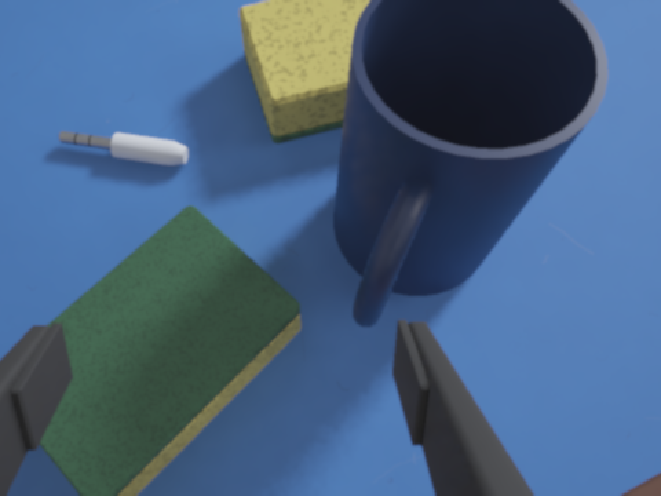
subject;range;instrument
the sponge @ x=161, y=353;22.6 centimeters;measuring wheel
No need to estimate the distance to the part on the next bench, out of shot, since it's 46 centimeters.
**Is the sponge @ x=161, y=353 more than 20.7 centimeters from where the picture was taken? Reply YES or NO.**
YES

